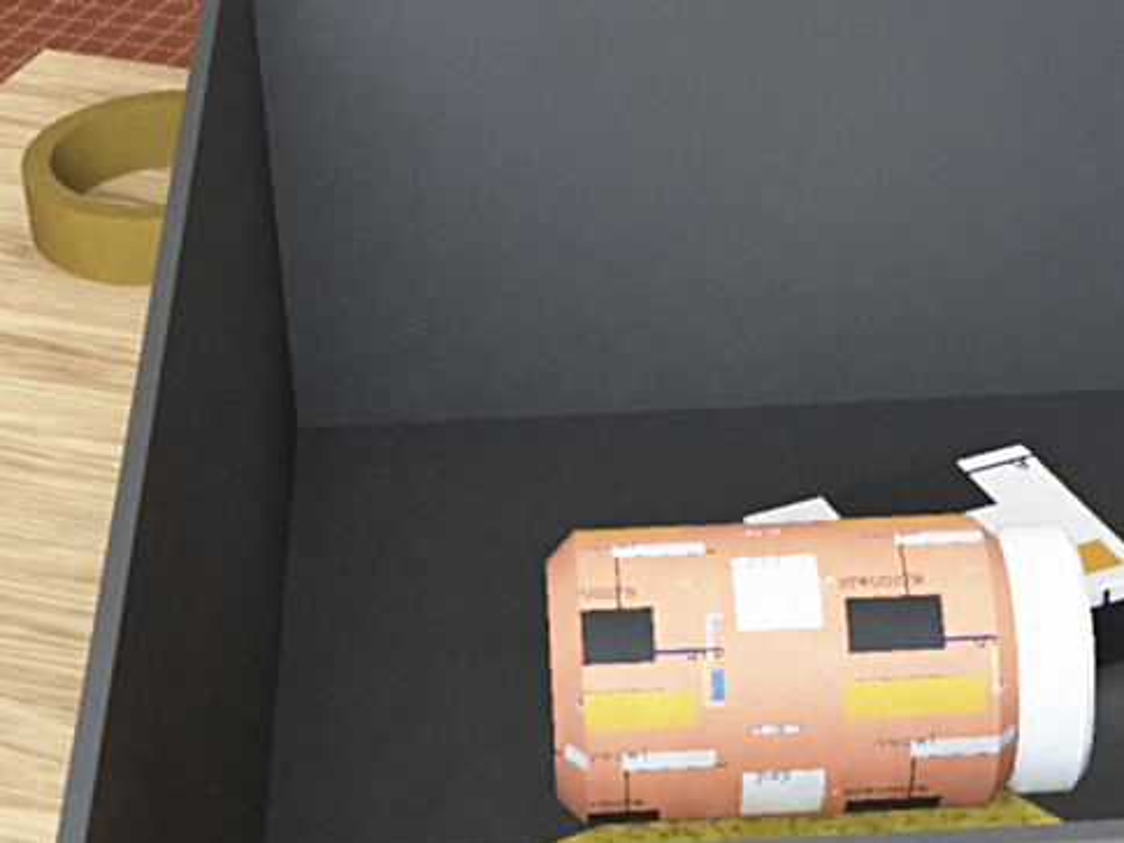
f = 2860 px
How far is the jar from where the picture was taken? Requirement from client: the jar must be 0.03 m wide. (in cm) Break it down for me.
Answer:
Real span ≈ 6.0 cm
Edge pixels: (815, 520), (828, 812)
Span in the image = √((828 - 815)² + (812 - 520)²) = 292 px
Distance from the camera = focal length · real span / span in the image = 2860 · 6.0 / 292 = 58.8 cm
